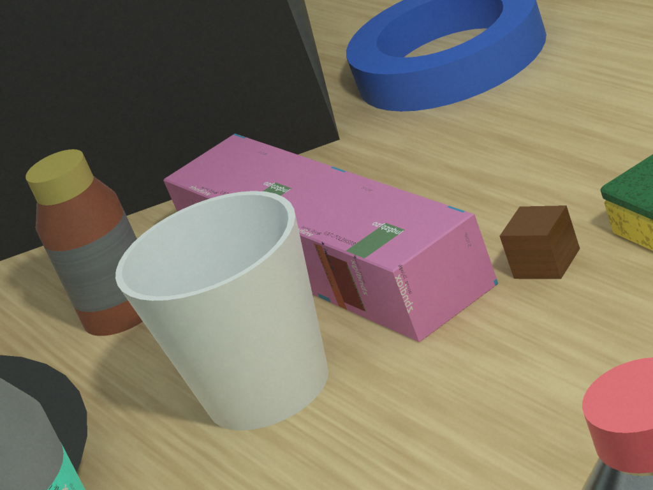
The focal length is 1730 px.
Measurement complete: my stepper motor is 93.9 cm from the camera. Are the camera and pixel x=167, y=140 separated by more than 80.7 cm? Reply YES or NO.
YES.
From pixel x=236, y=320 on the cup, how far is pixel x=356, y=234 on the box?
9.4 cm.
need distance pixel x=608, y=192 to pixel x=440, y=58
21 cm.
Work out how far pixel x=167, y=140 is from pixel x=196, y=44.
5.8 cm.
